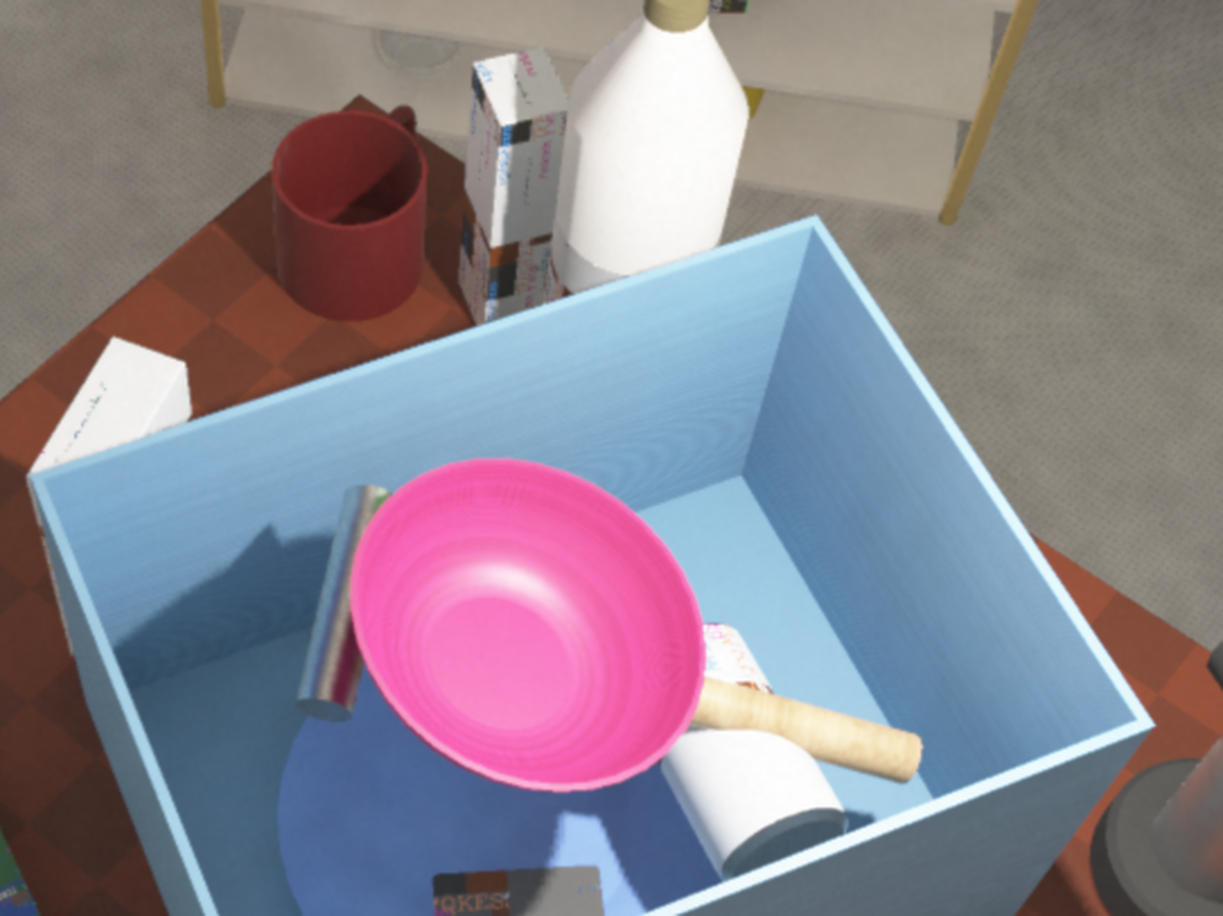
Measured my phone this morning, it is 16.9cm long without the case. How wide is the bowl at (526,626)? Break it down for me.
Distance from the camera ≈ 92.5 cm
Edge pixels: (361, 544), (694, 710)
Size in pixels = sqrt((694 - 361)^2 + (710 - 544)^2) = 372 px
Focal length ≈ 2090 px
Real size = distance from the camera * size in pixels / focal length = 92.5 * 372 / 2090 = 16.5 cm
